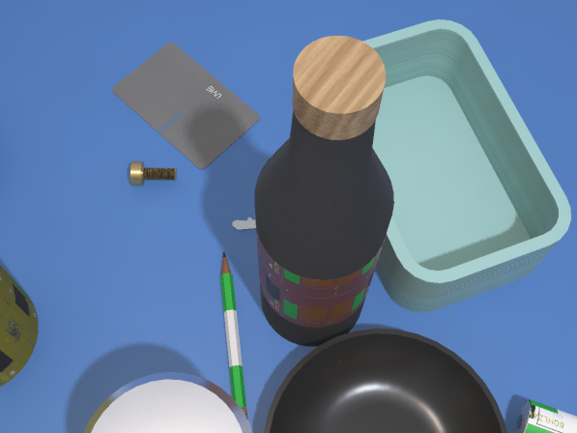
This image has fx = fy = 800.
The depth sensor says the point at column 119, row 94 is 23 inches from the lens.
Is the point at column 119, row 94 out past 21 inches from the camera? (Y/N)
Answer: Y
